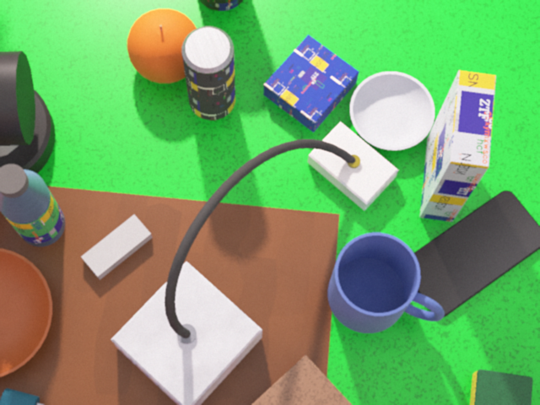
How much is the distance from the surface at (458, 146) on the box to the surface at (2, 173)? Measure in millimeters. roughly 432 mm
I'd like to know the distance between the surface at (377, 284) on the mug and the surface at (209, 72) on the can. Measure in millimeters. roughly 289 mm
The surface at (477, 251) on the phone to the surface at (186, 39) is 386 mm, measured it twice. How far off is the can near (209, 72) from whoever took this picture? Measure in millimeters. roughly 1026 mm
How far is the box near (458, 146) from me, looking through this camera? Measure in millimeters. roughly 952 mm
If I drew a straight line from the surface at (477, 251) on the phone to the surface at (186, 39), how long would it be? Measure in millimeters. 386 mm
